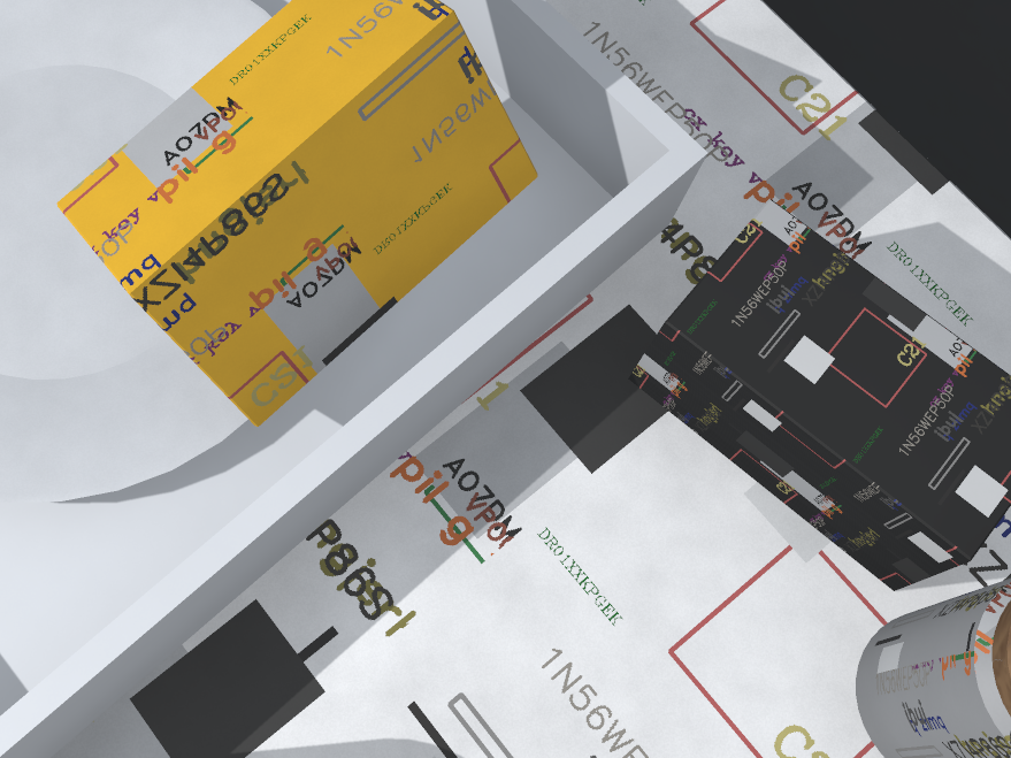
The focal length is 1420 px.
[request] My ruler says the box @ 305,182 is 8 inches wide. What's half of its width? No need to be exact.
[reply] That would be 4 inches.
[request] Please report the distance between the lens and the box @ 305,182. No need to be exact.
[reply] 27 inches.
